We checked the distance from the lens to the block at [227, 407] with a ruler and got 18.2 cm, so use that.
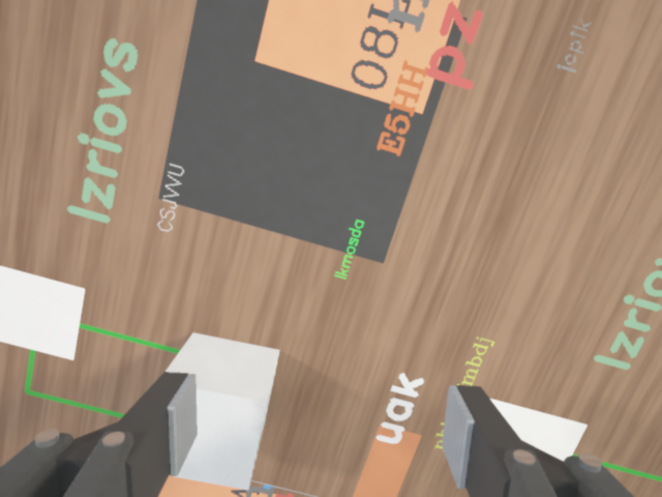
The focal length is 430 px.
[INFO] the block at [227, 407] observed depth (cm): 18.2
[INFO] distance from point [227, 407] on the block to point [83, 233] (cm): 11.2
